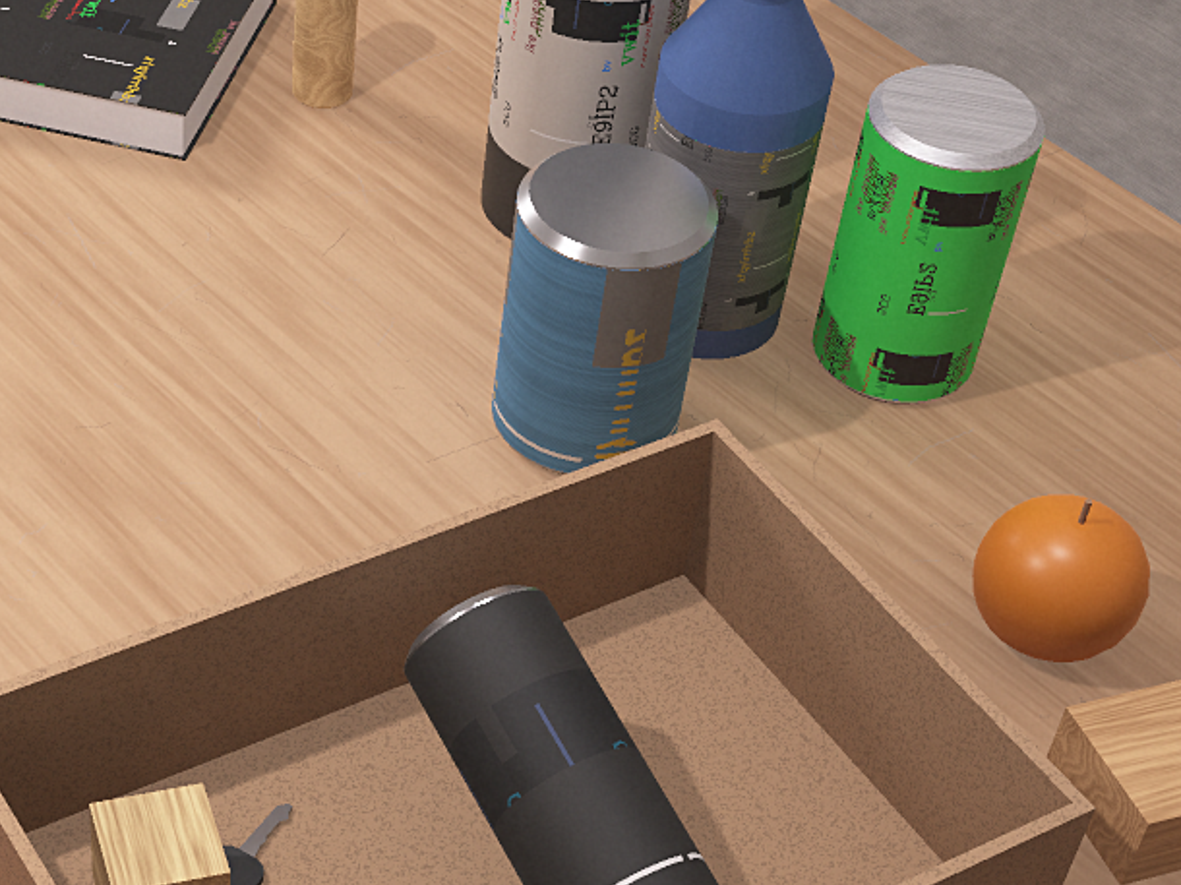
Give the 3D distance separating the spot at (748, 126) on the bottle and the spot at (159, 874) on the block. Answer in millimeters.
I get 377 mm.

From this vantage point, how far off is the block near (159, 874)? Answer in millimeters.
Somewhere near 765 mm.

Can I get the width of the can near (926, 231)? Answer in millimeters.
Probably around 64 mm.

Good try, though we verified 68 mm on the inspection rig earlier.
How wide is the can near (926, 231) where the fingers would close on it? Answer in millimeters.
You said it's 68 mm.

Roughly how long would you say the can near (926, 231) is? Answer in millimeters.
141 mm end to end.

